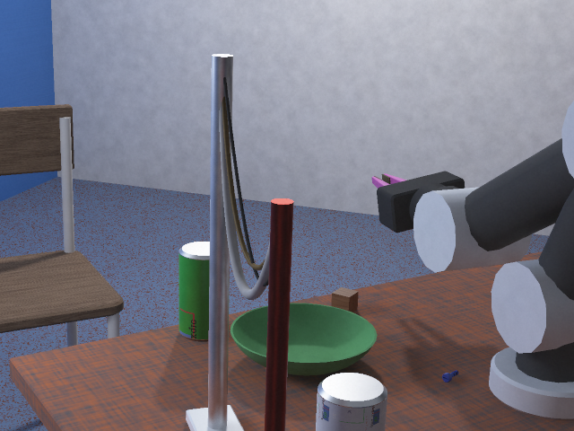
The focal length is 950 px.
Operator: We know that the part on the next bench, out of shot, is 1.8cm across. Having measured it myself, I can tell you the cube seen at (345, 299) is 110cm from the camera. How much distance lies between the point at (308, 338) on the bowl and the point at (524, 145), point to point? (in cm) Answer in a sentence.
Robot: The point at (308, 338) on the bowl and the point at (524, 145) are 255.9 cm apart.
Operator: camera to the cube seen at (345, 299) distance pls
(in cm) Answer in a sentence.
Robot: The camera sees the cube seen at (345, 299) at a depth of 110 cm.
